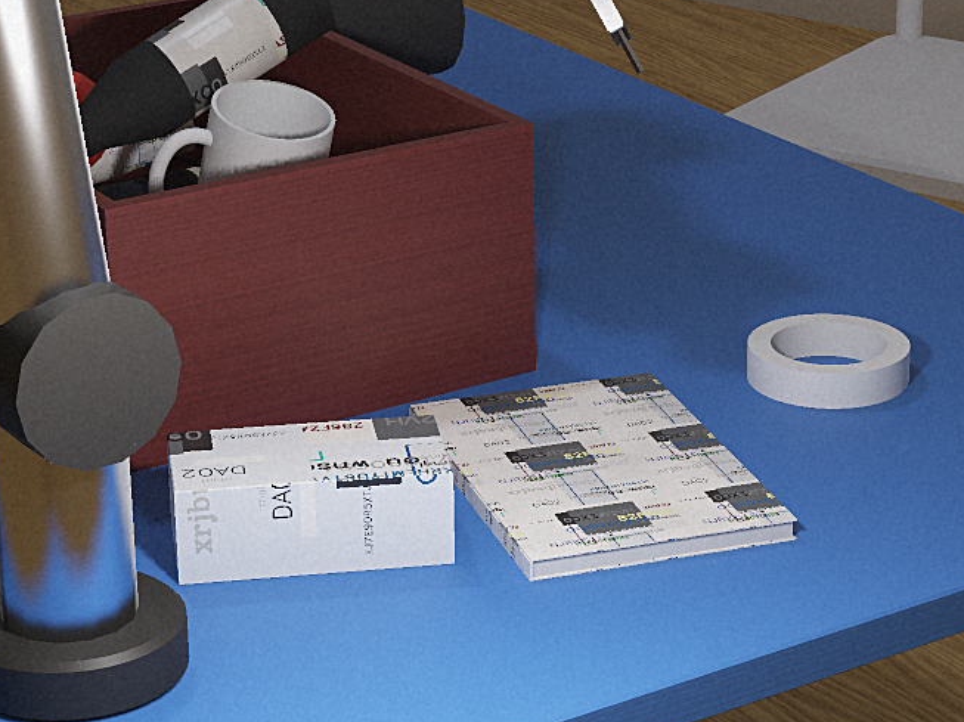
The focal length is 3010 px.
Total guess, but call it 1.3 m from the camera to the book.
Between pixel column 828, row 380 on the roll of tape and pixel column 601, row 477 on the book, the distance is 0.2 m.
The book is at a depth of 1.79 m.
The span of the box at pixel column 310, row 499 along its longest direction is 0.16 m.
